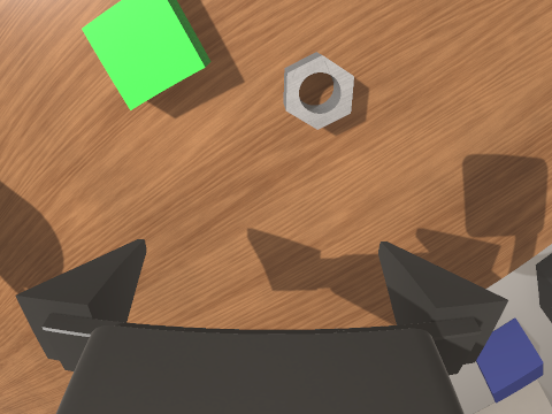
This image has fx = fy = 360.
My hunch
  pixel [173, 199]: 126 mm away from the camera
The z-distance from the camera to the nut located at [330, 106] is 138 mm.
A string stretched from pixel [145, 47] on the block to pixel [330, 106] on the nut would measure 75 mm.
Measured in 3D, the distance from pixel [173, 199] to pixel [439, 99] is 133 mm.
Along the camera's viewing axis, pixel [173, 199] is 166 mm out.
